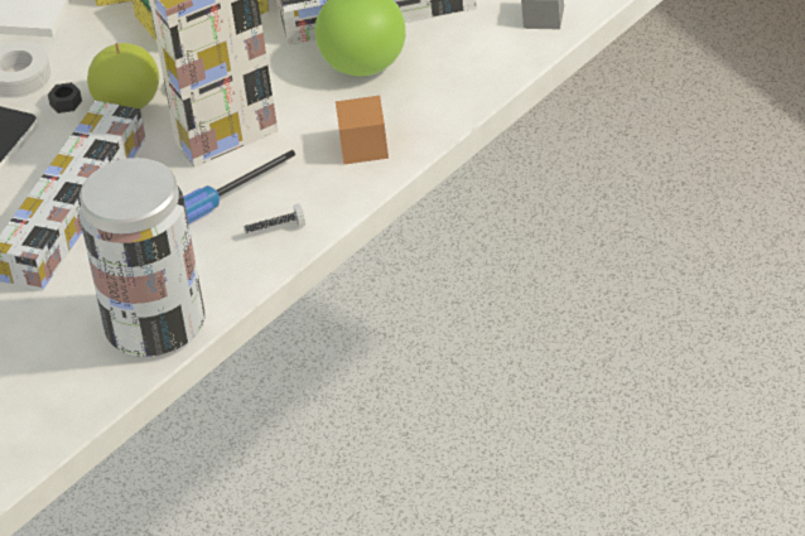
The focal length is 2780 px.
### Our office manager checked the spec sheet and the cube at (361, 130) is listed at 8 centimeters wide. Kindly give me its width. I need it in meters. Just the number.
0.08

